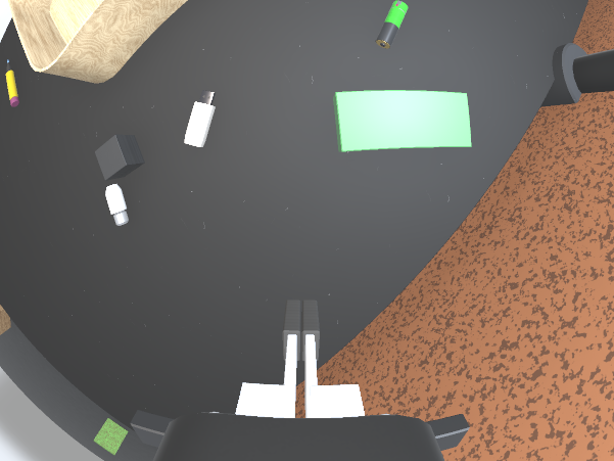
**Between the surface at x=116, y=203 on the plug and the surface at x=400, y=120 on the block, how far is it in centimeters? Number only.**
27.3

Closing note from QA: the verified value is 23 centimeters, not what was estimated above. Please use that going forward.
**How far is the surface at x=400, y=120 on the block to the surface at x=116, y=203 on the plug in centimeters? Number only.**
23

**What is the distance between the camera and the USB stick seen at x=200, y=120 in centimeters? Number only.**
17.9

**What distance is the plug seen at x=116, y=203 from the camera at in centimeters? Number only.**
19.2

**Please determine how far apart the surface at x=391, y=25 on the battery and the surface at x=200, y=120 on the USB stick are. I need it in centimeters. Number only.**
15.8

